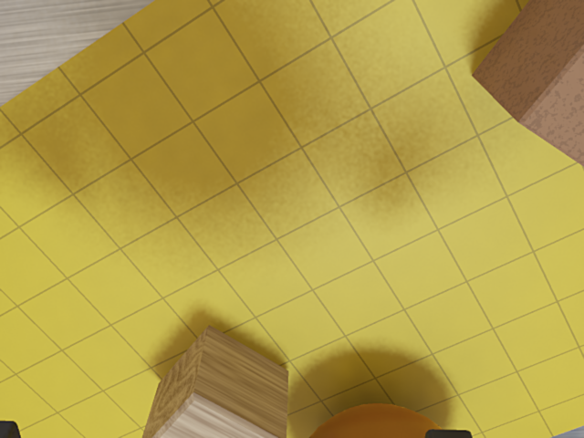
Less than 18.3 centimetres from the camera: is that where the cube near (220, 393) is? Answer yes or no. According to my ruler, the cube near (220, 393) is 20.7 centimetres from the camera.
no
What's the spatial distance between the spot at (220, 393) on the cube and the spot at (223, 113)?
9.9 centimetres
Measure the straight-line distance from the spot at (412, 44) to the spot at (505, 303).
10.9 centimetres
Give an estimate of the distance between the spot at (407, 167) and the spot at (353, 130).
2.3 centimetres
